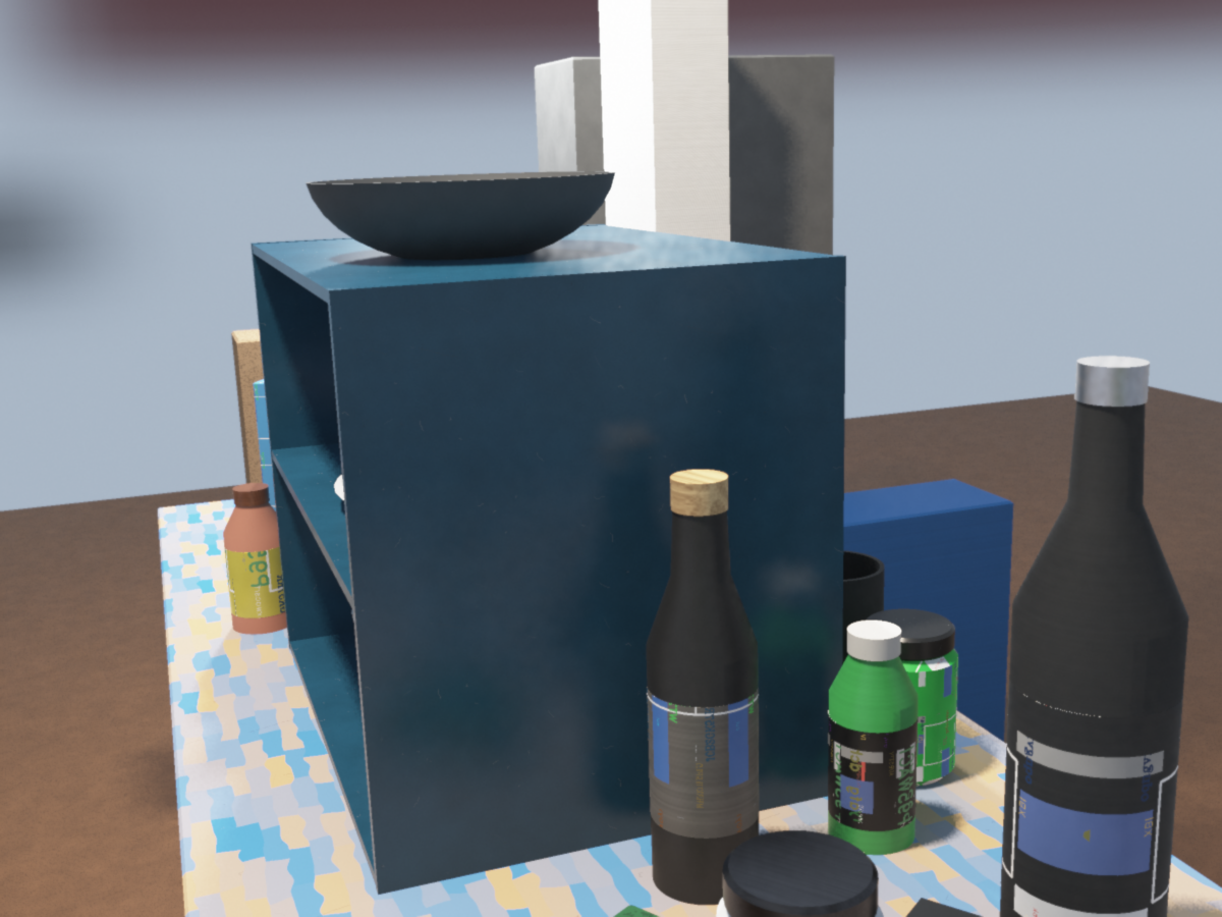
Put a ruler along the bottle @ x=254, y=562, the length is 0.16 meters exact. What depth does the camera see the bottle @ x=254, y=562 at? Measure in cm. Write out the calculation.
True size ≈ 16.0 cm (given)
Opposite edges: (245, 484), (259, 632)
Size in the image = sqrt((259 - 245)^2 + (632 - 484)^2) = 149 px
Focal length ≈ 1320 px
Distance from the camera = focal length * true size / size in the image = 1320 * 16.0 / 149 = 141.7 cm
